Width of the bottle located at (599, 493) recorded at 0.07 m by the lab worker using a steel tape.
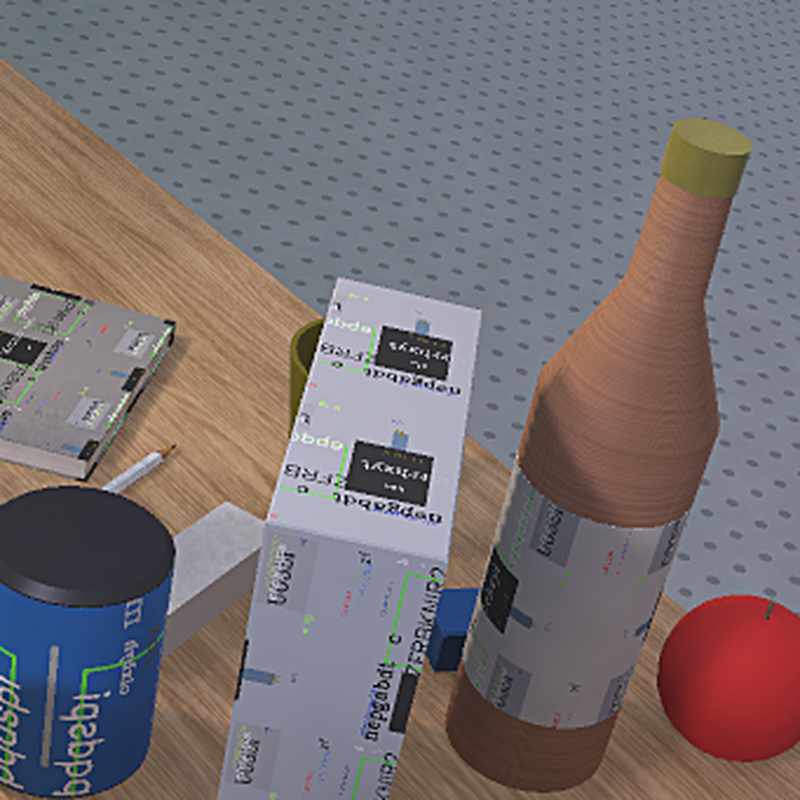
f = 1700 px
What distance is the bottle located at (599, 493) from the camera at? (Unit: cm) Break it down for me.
Actual span = 7.0 cm (as stated)
Endpoints: (527, 426), (698, 483)
Span in the image = √((698 − 527)² + (483 − 426)²) = 180 px
Distance = focal length × actual span / span in the image = 1700 × 7.0 / 180 = 66.1 cm
